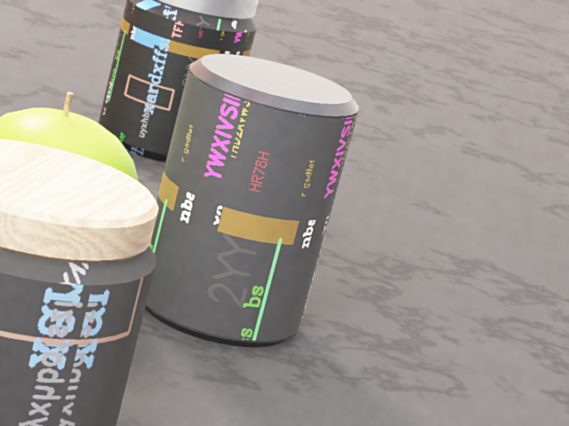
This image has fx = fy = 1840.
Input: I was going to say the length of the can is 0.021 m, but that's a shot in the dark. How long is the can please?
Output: roughly 0.125 m
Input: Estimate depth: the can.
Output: roughly 0.756 m
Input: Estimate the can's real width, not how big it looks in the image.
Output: roughly 0.072 m
